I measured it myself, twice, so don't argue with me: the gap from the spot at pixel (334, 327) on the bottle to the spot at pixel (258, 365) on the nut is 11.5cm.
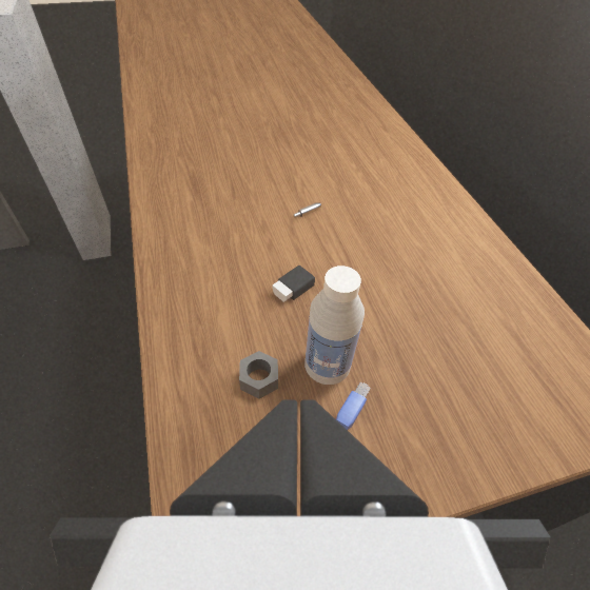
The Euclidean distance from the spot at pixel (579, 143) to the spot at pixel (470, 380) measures 48.8cm.
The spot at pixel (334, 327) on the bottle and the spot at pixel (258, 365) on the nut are 11.5cm apart.
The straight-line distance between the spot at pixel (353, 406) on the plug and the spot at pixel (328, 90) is 70.7cm.
